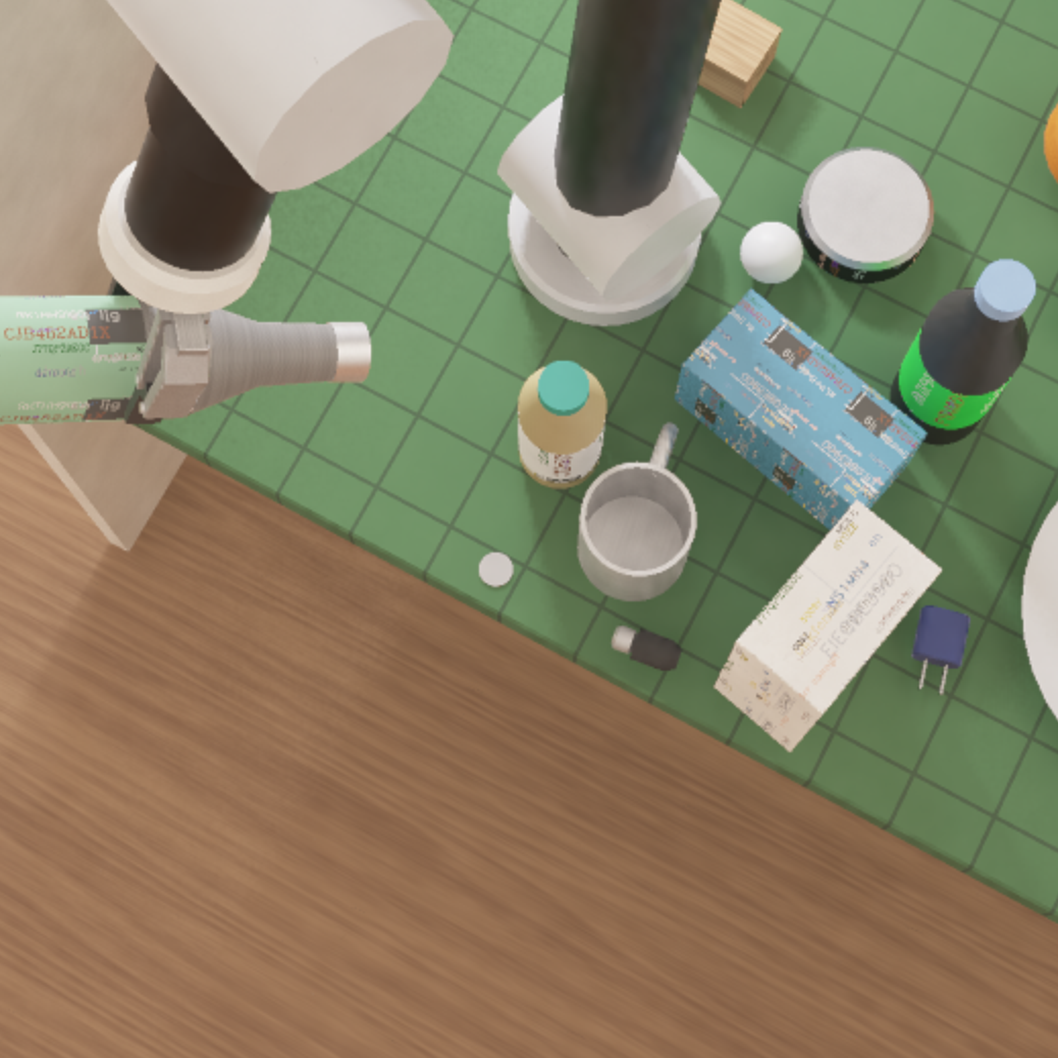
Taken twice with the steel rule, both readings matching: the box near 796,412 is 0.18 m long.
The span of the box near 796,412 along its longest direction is 0.18 m.
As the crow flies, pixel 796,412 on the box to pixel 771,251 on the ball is 0.16 m.
